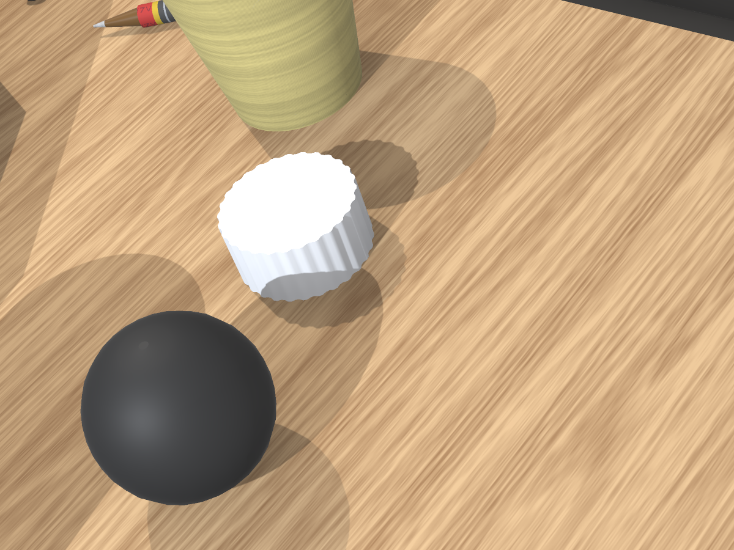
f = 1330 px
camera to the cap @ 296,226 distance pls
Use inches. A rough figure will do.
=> 17
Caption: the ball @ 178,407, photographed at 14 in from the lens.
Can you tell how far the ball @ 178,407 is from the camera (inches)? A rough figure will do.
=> 14
